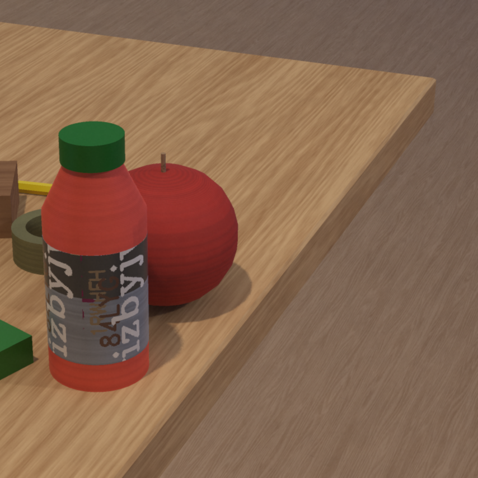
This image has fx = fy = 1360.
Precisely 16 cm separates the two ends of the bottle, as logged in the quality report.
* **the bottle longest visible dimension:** 16 cm
